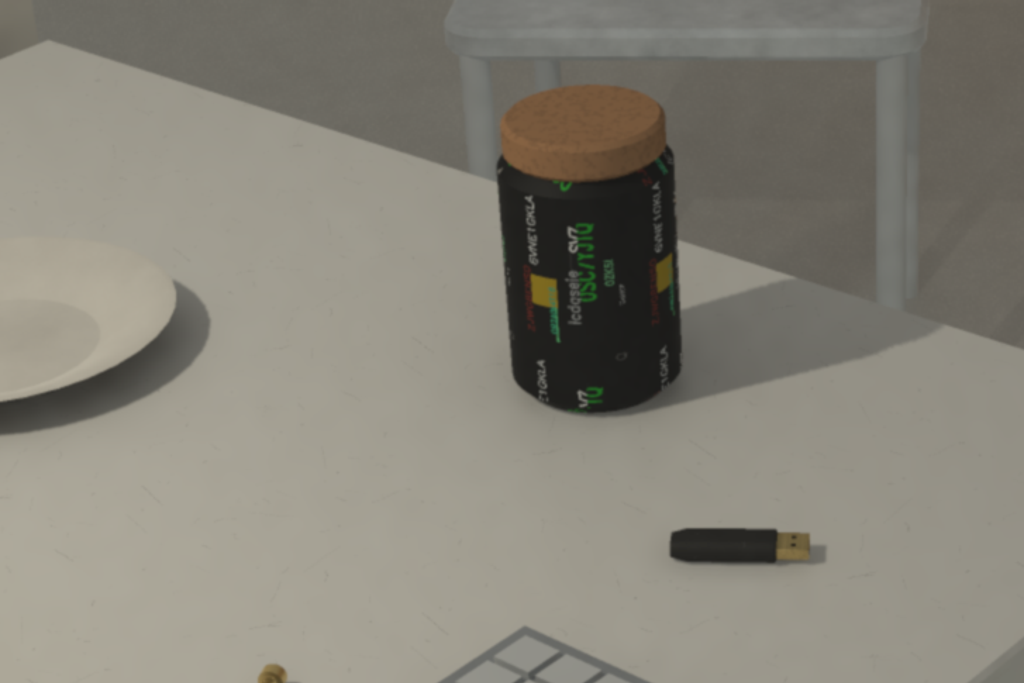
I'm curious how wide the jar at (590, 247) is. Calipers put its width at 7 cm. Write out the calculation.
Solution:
True span = 7.0 cm (your figure)
So the width is 7.0 cm.
